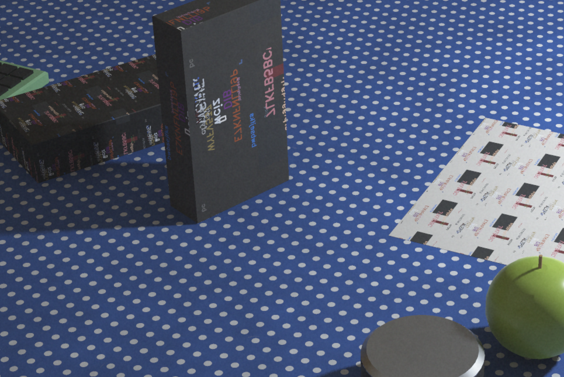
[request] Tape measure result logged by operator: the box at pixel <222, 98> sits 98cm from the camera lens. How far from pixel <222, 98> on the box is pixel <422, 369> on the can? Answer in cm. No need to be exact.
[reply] 25
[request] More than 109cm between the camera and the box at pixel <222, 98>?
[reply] Nope
